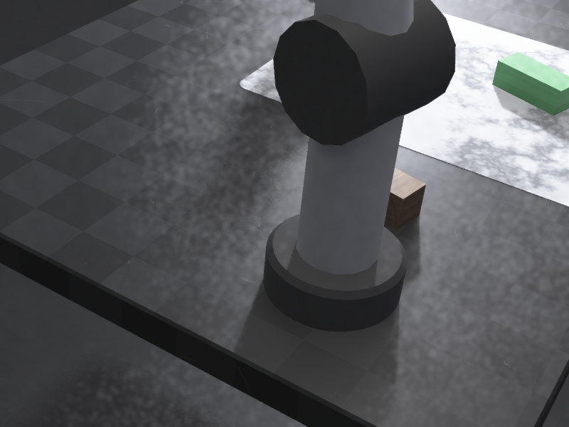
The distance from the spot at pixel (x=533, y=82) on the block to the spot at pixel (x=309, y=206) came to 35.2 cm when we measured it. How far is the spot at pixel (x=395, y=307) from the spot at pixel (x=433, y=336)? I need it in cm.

2.9 cm

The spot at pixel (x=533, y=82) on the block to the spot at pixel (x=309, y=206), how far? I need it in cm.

35.2 cm

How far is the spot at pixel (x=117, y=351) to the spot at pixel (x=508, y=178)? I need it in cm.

84.2 cm

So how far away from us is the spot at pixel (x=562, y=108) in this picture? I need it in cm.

79.1 cm

